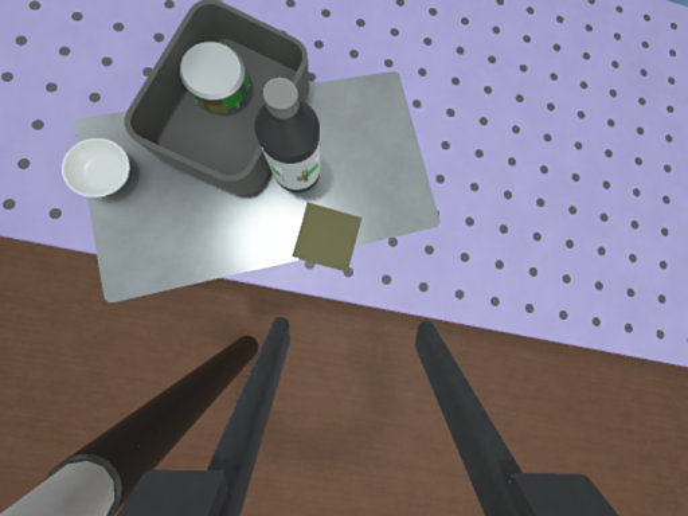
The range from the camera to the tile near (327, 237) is 360mm.
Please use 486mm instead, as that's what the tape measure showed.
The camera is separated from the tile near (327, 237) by 486mm.
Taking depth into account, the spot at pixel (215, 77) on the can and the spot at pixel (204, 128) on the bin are 92mm apart.
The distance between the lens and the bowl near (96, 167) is 455mm.
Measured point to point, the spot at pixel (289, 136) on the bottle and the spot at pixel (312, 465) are 1518mm apart.
